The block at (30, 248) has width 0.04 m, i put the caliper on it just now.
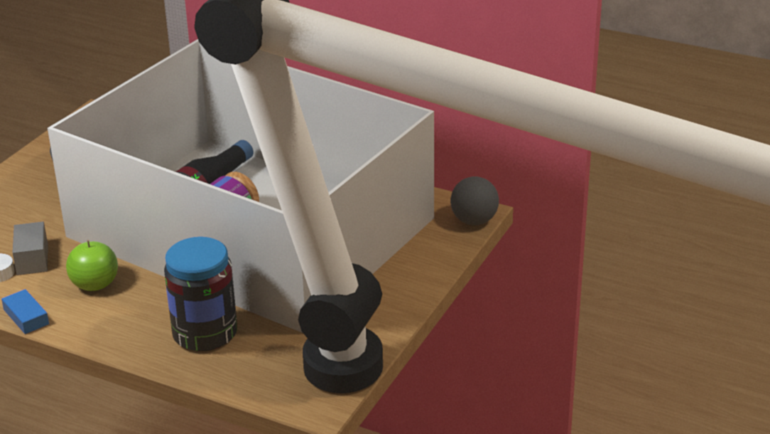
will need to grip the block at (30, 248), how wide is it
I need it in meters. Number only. 0.04
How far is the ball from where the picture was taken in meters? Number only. 1.77
